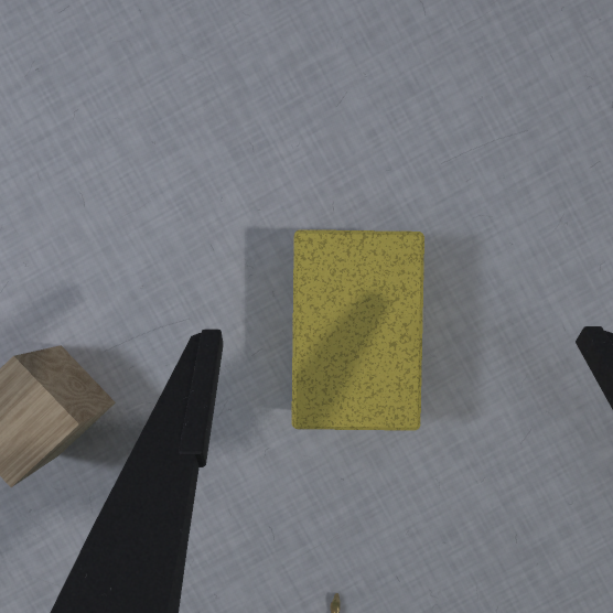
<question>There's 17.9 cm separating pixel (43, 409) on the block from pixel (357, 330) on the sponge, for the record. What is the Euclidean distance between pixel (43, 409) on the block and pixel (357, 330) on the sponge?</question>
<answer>17.9 cm</answer>
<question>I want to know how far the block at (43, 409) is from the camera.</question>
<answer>26.6 cm</answer>
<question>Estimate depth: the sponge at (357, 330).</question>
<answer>27.3 cm</answer>
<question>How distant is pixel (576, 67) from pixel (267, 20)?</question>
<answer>20.2 cm</answer>
